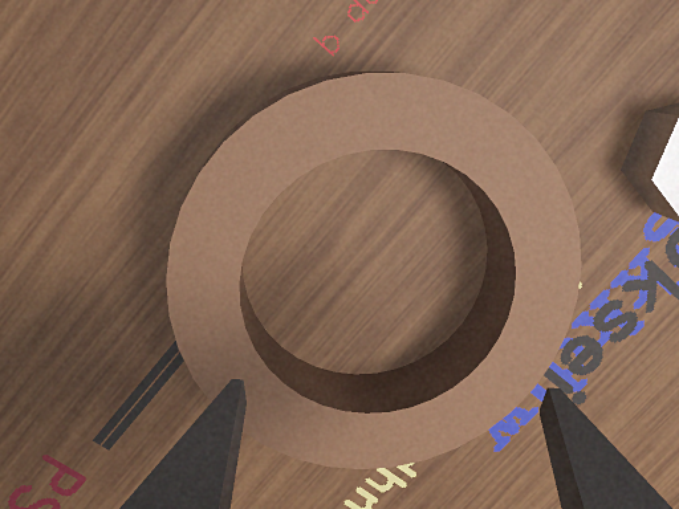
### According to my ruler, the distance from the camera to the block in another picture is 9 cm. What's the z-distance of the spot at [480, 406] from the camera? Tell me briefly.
The distance between the lens and the spot at [480, 406] is 18.8 cm.

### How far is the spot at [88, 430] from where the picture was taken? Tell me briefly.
Seen from the camera, the spot at [88, 430] lies at a depth of 20.2 cm.

